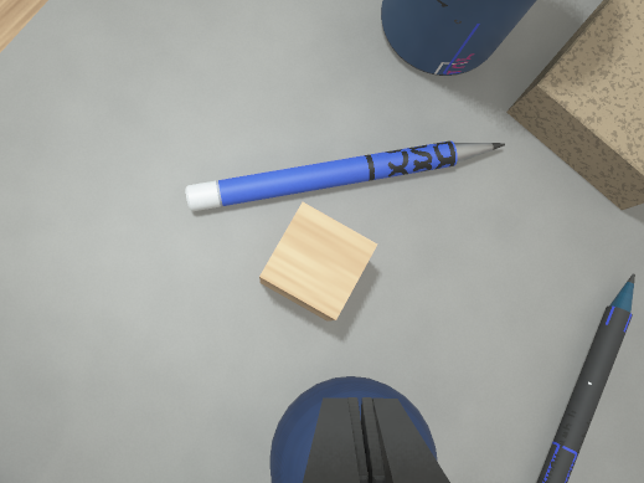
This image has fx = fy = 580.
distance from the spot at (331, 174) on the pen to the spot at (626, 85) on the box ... 11.7 centimeters
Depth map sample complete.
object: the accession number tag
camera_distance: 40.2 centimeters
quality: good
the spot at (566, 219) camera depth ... 24.8 centimeters
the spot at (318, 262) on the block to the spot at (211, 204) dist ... 5.2 centimeters
